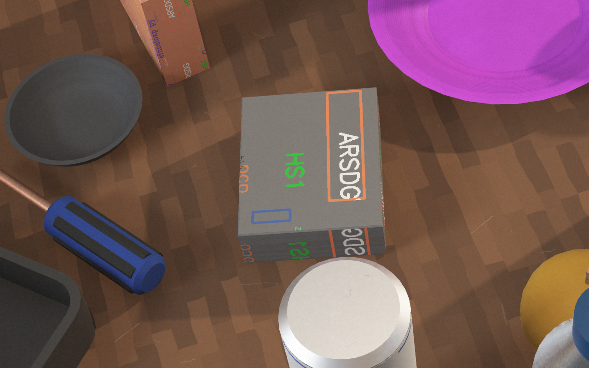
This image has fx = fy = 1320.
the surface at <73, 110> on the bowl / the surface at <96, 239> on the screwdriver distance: 11 centimetres.
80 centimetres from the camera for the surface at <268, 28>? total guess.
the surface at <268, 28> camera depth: 79 centimetres.
